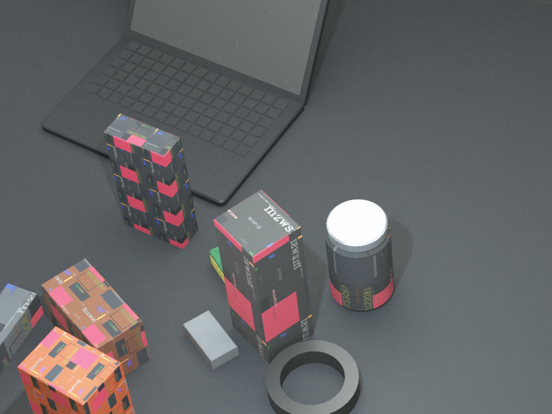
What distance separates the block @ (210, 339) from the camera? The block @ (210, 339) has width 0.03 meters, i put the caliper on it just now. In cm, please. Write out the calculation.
Real span = 3.0 cm (as stated)
Edge pixels: (197, 349), (223, 329)
Span in pixels = sqrt((223 - 197)**2 + (349 - 329)**2) = 33 px
Focal length ~ 1670 px
Depth = focal length * real span / span in pixels = 1670 * 3.0 / 33 = 151.8 cm
